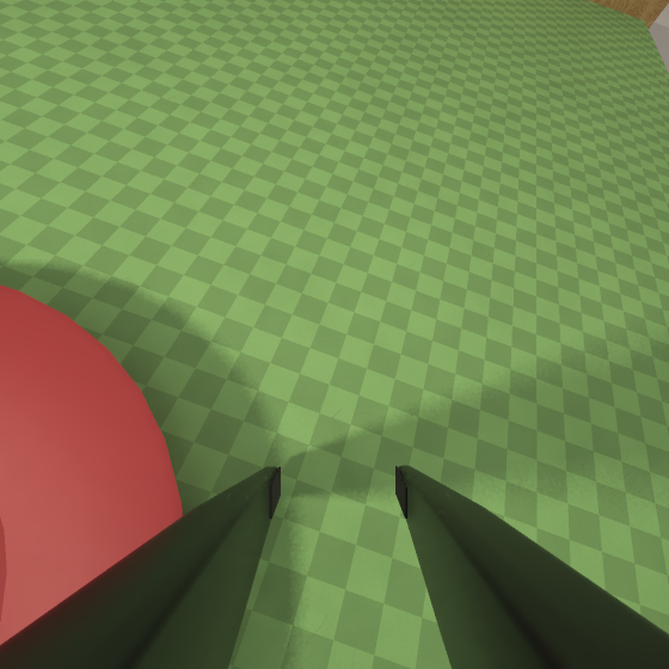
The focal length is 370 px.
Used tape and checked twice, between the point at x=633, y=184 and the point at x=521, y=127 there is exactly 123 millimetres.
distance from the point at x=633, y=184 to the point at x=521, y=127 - 123 millimetres
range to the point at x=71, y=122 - 261 millimetres
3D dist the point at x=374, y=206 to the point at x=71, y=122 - 224 millimetres
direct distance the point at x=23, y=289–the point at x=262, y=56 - 309 millimetres
